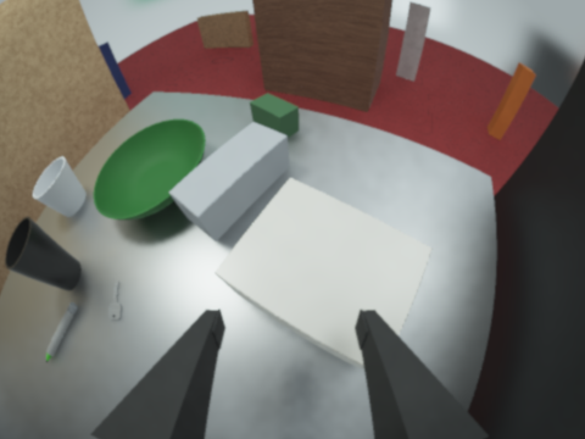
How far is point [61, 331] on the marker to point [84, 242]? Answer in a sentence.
The direct distance between point [61, 331] on the marker and point [84, 242] works out to 13.9 centimeters.

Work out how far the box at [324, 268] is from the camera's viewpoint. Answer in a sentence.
Relative to the camera, the box at [324, 268] sits at a depth of 16.5 centimeters.

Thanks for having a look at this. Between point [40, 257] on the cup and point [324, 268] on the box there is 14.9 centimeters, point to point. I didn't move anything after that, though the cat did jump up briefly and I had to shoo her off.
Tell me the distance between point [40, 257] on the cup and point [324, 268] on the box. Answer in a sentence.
Point [40, 257] on the cup and point [324, 268] on the box are 14.9 centimeters apart.

